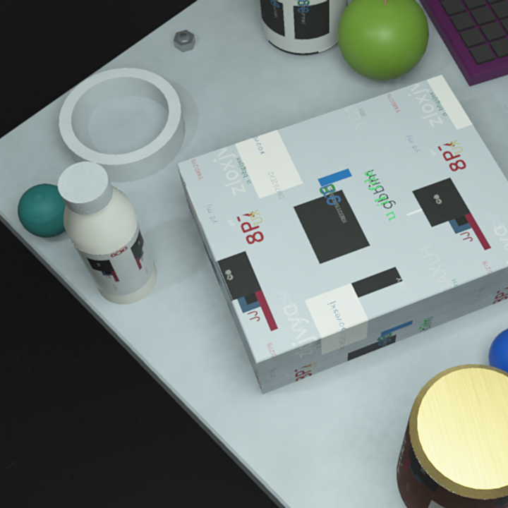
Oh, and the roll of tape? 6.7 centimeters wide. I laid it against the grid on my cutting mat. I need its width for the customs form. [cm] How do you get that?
Real span = 6.7 cm (given)
No estimate is needed, so the answer is 6.7 cm.
